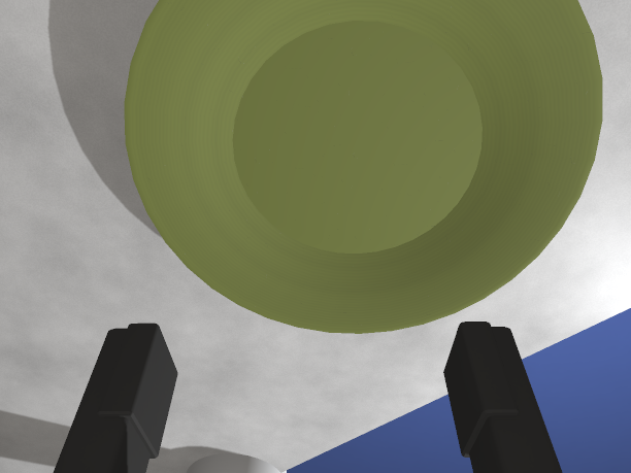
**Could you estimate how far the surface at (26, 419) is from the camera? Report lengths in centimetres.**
38.1 centimetres.

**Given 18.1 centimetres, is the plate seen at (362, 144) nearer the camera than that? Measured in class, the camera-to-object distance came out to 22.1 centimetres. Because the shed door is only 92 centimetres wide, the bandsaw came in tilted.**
No.

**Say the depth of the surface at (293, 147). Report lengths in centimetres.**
22.3 centimetres.

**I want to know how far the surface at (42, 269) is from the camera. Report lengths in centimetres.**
27.5 centimetres.

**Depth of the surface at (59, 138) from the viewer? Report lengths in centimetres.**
22.8 centimetres.

